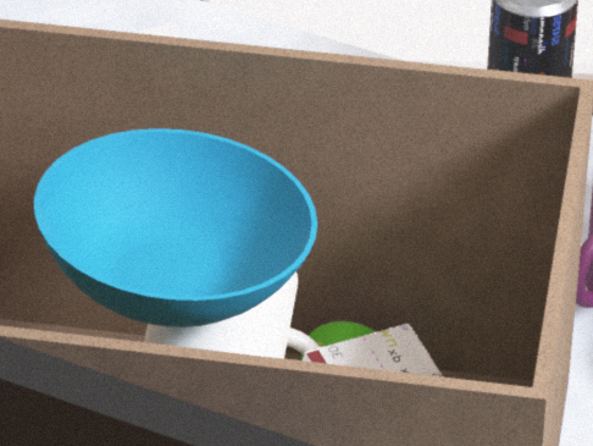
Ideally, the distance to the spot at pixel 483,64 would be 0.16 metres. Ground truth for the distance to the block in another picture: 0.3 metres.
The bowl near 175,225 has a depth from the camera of 1.79 metres.
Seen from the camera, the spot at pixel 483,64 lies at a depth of 2.96 metres.
